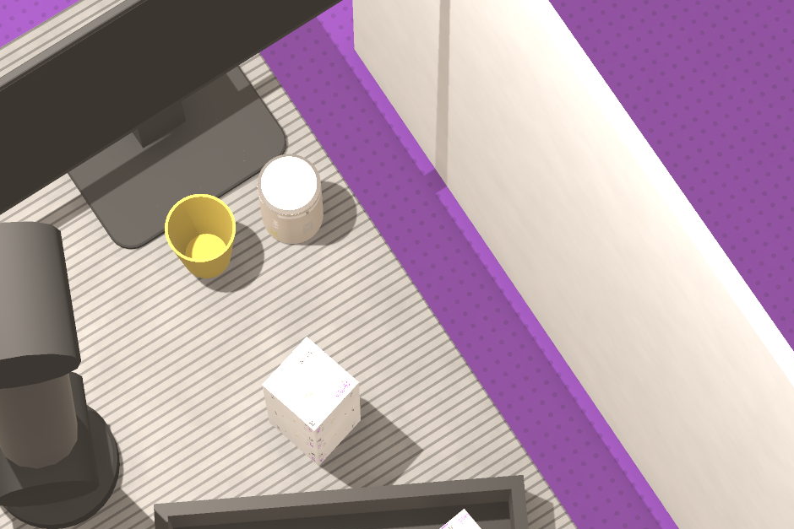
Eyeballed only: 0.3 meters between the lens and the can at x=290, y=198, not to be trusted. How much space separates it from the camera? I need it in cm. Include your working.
Physical size ≈ 6.4 cm
Edges: (259, 201), (321, 196)
Apparent size = √((321 − 259)² + (201 − 196)²) = 62 px
Focal length ≈ 2800 px
Depth = focal length × physical size ÷ apparent size = 2800 × 6.4 ÷ 62 = 289.0 cm
